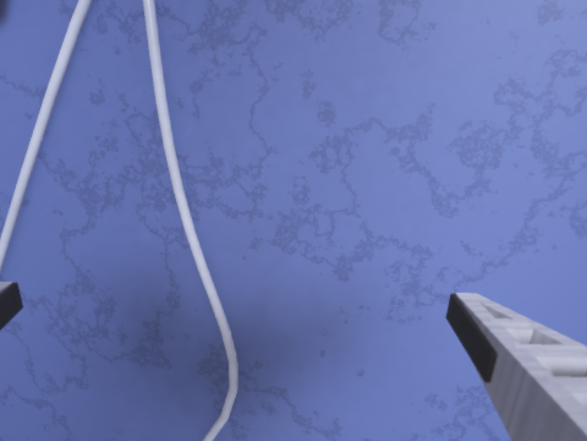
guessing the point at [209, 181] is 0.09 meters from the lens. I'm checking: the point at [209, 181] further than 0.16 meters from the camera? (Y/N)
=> Y
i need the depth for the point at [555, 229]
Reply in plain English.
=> It's 0.21 meters away.
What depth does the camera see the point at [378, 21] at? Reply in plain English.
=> Looks like 0.2 meters.
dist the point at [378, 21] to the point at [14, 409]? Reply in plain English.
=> Around 0.39 meters.
